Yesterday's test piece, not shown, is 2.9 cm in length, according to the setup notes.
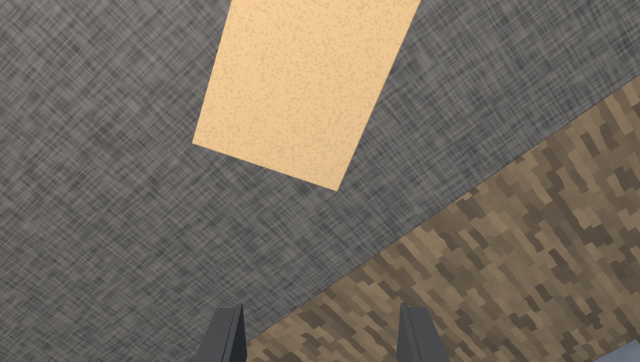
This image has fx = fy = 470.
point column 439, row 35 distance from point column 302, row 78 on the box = 13.2 cm
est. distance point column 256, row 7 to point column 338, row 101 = 8.5 cm
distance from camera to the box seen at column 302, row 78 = 33.4 cm
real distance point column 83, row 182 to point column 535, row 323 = 166.3 cm
